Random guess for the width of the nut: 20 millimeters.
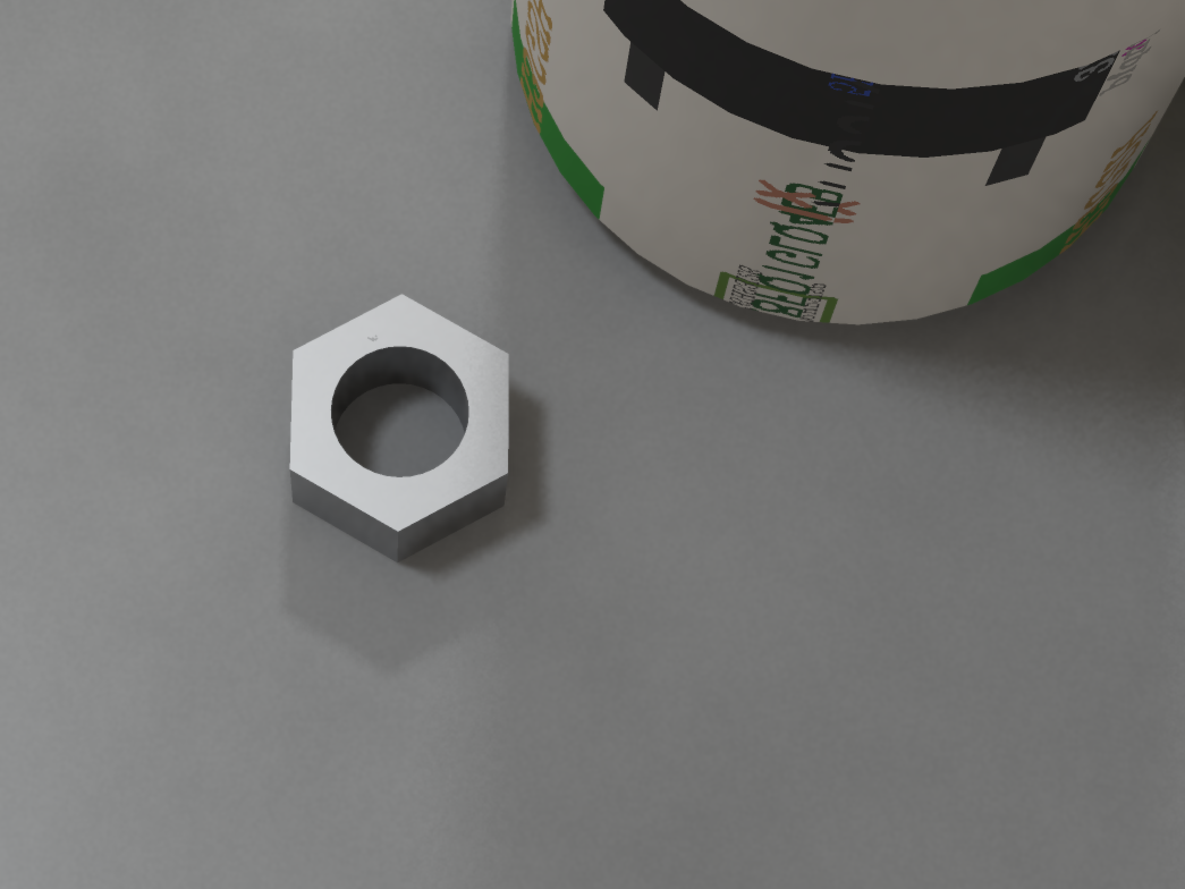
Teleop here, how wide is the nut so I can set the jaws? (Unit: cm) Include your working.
Depth ≈ 39.1 cm
Edge pixels: (292, 426), (507, 429)
Size in the image = √((507 − 292)² + (429 − 426)²) = 215 px
Focal length ≈ 3320 px
True size = depth × size in the image / focal length = 39.1 × 215 / 3320 = 2.5 cm
